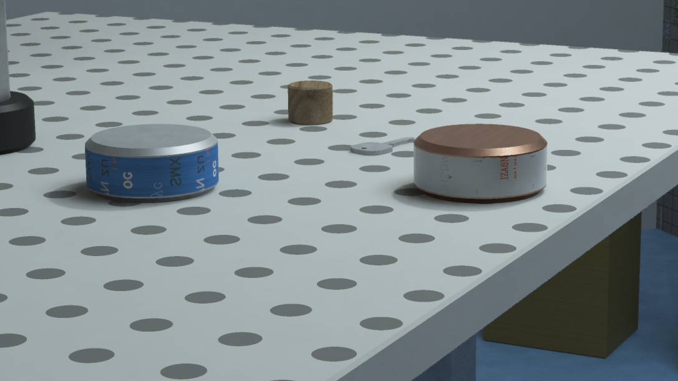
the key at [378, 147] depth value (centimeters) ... 122.2
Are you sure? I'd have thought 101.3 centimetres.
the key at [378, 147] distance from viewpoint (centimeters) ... 122.2
